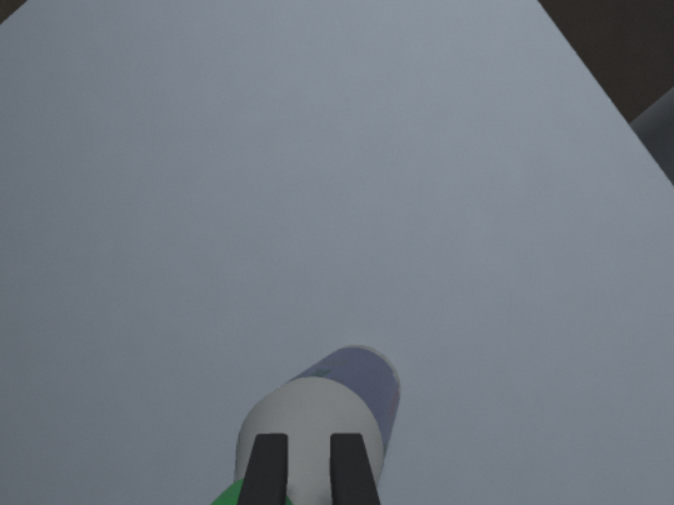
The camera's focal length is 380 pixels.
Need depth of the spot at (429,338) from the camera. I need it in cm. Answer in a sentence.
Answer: Along the camera's viewing axis, the spot at (429,338) is 29 centimetres out.
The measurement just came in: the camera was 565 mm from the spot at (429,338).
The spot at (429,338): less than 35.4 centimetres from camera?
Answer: No
